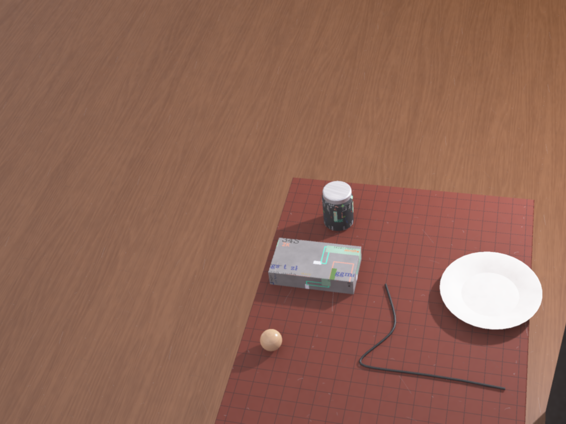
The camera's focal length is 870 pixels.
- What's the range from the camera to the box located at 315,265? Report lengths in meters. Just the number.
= 1.8
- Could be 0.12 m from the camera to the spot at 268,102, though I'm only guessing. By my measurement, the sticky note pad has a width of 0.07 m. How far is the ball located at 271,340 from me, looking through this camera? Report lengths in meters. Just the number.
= 1.68
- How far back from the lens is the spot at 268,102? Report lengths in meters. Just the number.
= 3.66
